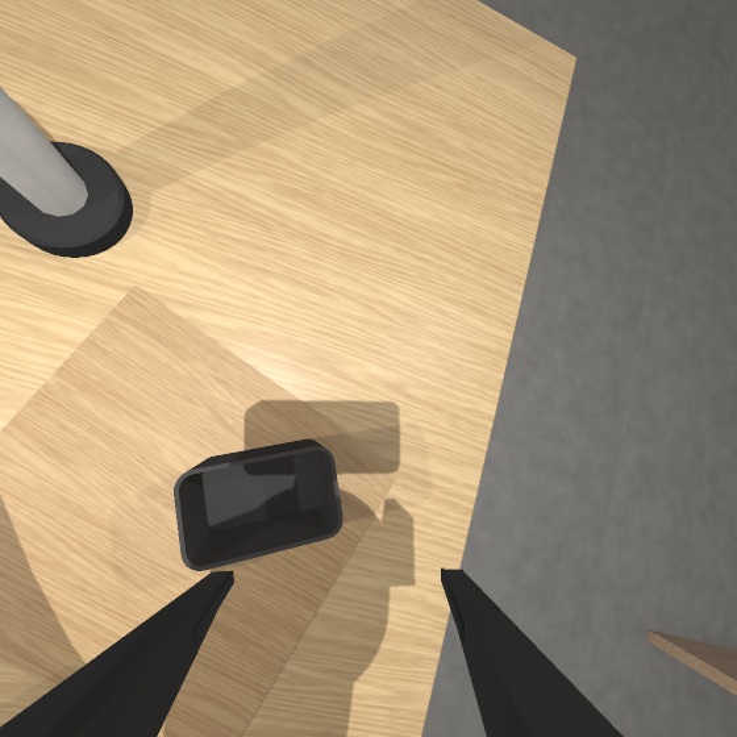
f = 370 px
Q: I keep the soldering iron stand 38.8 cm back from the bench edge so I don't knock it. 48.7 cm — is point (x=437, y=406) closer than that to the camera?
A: Yes.
